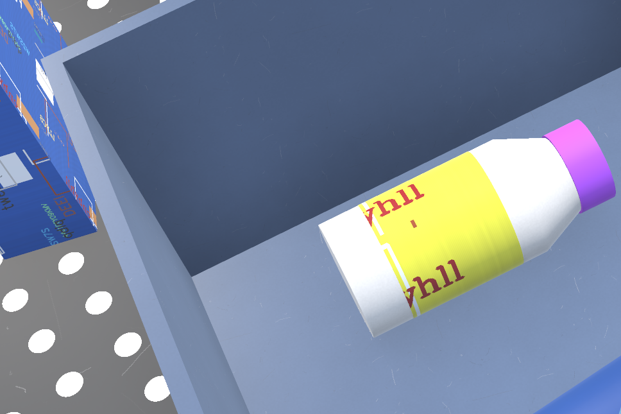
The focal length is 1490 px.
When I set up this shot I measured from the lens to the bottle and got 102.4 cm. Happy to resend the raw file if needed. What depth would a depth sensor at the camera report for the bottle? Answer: 102.4 cm
